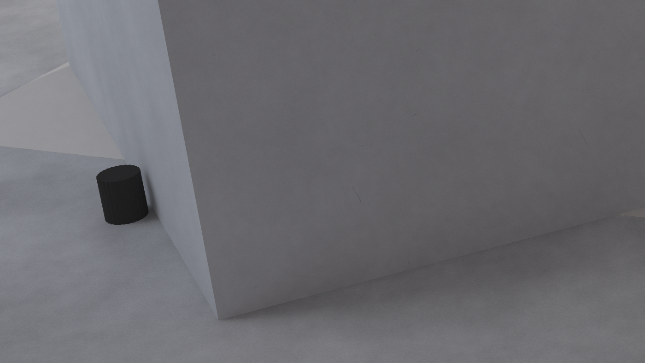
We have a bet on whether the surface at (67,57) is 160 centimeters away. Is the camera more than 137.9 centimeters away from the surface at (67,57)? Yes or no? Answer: No
